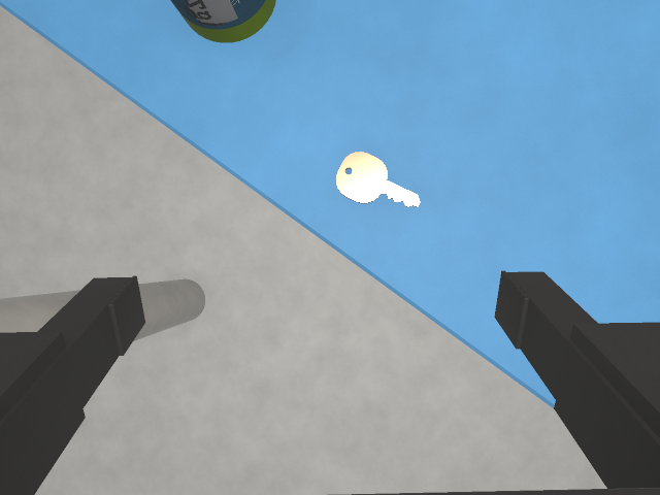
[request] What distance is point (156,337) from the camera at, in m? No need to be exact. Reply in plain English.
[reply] Roughly 0.96 m.
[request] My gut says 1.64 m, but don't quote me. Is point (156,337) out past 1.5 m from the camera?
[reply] No.
